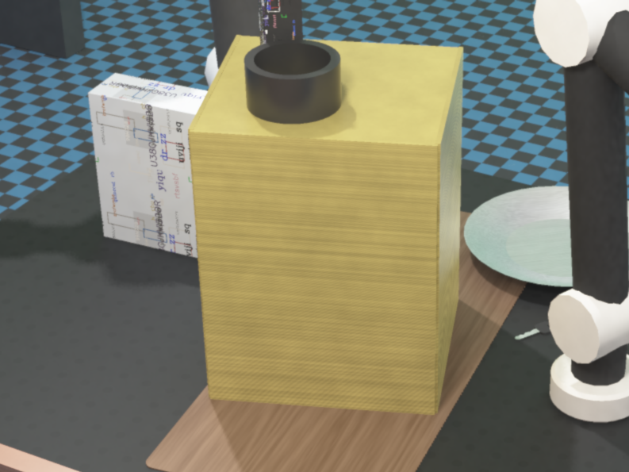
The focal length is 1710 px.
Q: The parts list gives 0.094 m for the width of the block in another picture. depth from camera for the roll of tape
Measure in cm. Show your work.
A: Real size ≈ 9.3 cm
Endpoints: (245, 82), (340, 80)
Size in pixels = sqrt((340 - 245)^2 + (82 - 80)^2) = 95 px
Distance = focal length * real size / size in pixels = 1710 * 9.3 / 95 = 167.4 cm
